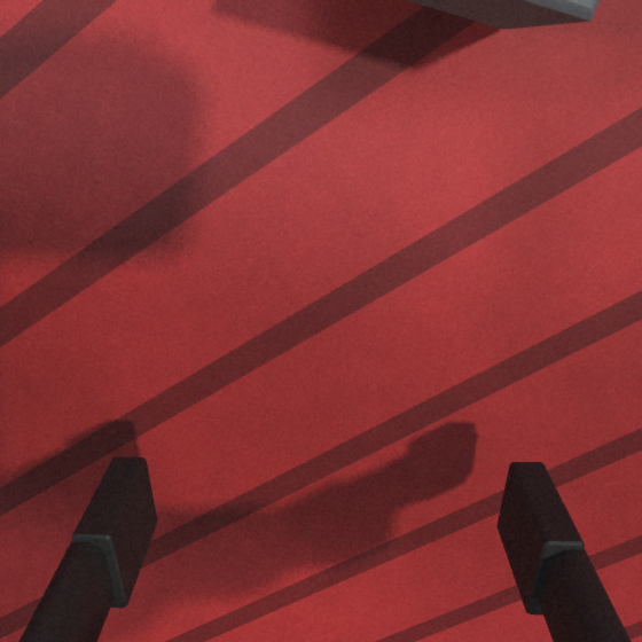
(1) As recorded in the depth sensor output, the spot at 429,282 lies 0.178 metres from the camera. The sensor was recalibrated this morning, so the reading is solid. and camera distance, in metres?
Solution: 0.178 m
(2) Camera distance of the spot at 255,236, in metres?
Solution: Roughly 0.171 m
